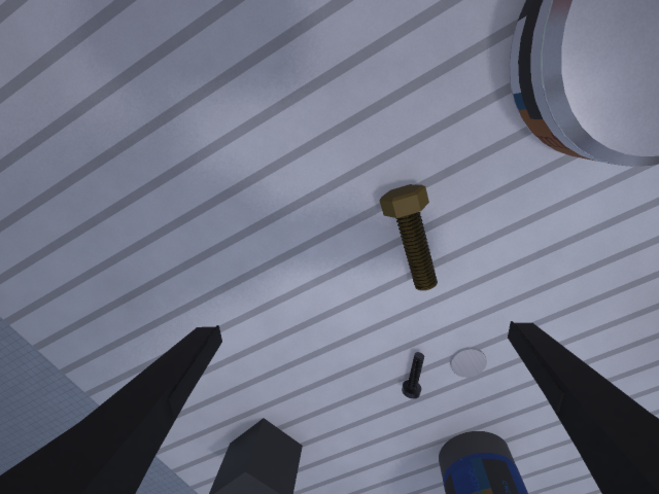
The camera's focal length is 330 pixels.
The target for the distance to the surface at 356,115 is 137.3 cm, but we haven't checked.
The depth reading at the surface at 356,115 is 14.4 cm.
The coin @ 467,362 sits 18.4 cm from the camera.
